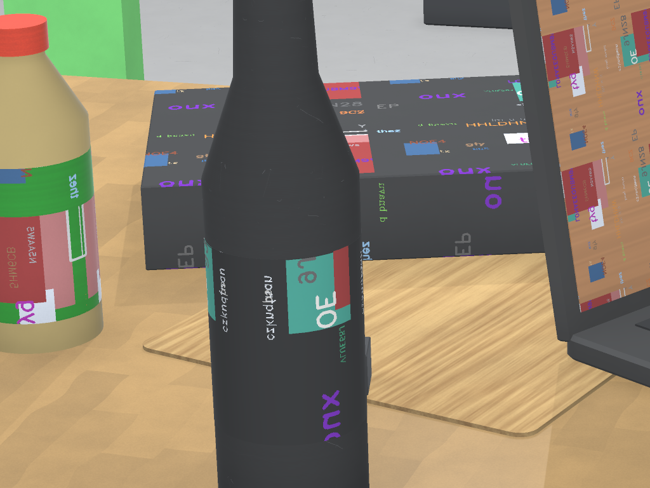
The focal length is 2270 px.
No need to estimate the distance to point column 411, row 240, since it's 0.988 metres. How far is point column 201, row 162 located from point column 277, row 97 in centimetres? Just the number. 30.4
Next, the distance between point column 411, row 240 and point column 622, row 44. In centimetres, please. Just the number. 15.2
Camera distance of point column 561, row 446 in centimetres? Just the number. 80.5
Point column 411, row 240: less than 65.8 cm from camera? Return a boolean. False
